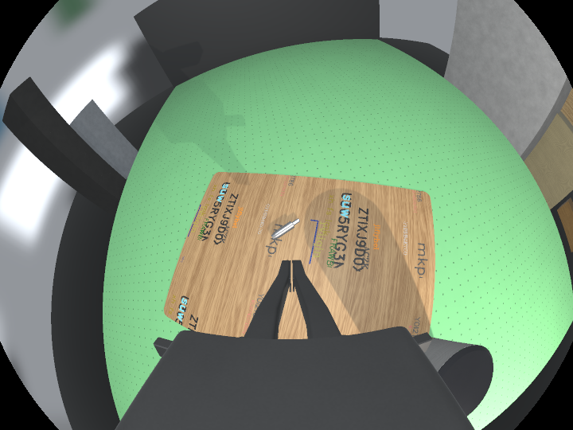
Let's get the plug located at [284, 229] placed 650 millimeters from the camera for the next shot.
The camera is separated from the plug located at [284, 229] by 255 millimeters.
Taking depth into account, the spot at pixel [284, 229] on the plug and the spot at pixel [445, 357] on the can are 229 millimeters apart.
